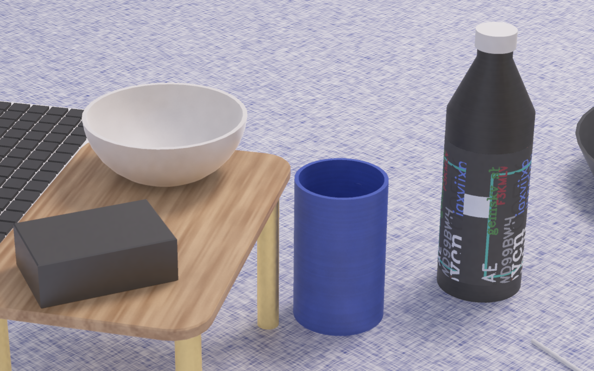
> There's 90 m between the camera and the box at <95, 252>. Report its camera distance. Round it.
It looks closer to 90 cm, so I'd double-check that 90 m.
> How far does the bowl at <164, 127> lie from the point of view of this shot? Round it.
110 cm
